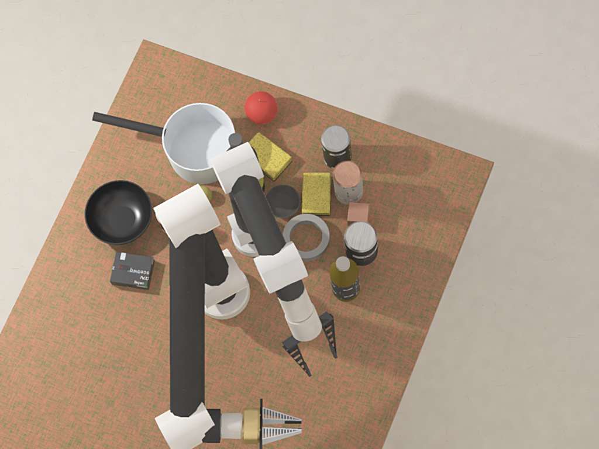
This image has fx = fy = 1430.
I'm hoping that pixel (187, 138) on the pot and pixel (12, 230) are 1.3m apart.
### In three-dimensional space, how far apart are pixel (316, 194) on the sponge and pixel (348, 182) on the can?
0.12m

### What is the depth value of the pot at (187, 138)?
3.41m

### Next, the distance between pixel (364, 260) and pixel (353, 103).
1.17m

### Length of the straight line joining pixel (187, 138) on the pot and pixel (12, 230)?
1.06m

